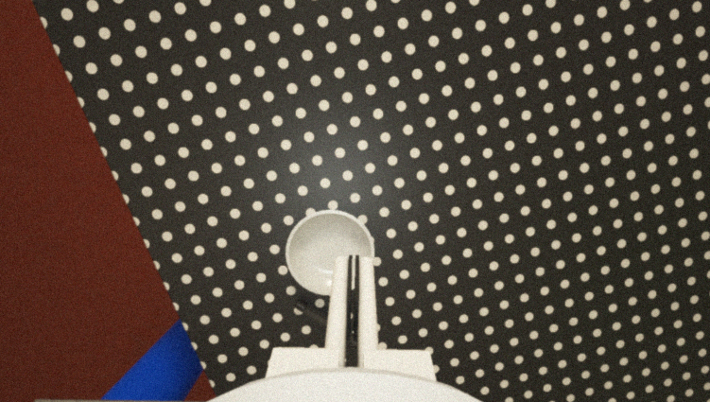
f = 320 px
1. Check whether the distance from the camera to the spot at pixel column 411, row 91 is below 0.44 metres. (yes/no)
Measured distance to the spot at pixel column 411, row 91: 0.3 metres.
yes
